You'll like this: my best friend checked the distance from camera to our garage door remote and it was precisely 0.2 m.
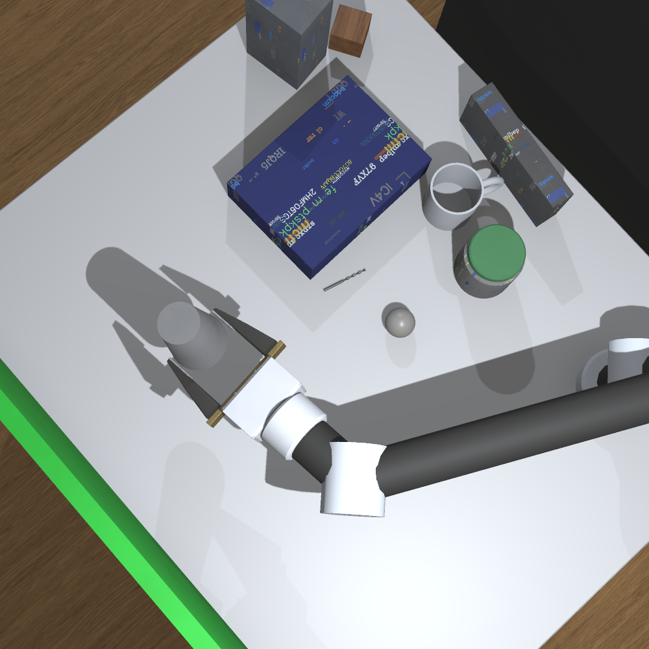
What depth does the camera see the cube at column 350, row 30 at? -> 1.5 m.
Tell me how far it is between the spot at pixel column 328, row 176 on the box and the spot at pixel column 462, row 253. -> 0.2 m.
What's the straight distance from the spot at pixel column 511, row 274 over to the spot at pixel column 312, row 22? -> 0.4 m.
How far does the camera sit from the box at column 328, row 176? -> 1.5 m.
